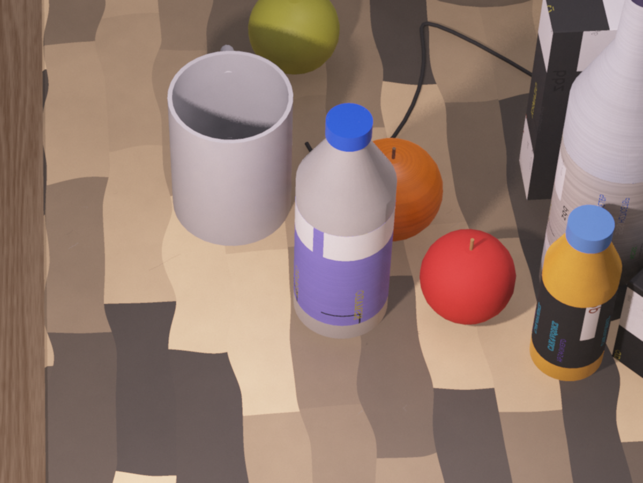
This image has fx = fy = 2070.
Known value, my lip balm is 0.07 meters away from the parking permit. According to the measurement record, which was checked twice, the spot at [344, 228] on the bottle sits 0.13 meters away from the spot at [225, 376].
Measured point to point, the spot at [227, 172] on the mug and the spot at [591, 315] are 0.24 meters apart.
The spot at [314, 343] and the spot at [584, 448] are 0.18 meters apart.
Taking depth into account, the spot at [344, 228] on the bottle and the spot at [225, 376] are 0.13 meters apart.
